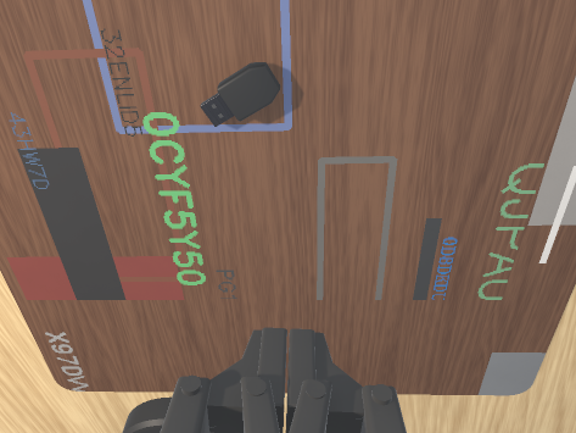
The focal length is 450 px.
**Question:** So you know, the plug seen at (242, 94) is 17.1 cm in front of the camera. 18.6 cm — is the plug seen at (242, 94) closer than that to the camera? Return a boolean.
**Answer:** True

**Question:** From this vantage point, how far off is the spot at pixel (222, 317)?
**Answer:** 25 cm.

